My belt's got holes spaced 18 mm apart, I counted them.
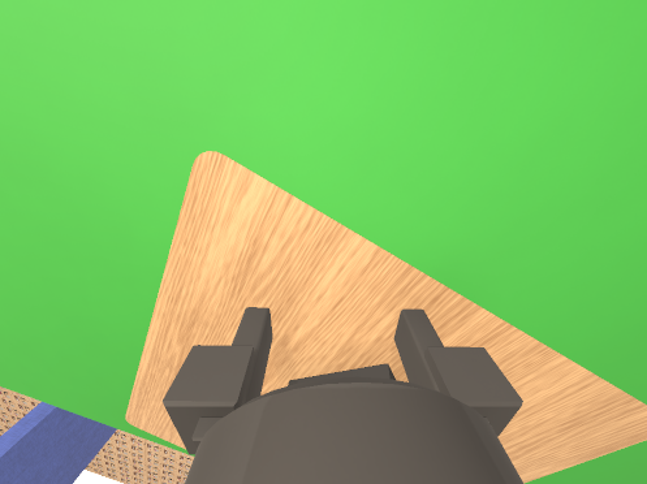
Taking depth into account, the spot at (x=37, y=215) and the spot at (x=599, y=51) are 265 mm apart.
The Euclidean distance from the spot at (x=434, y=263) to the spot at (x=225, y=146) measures 110 mm.
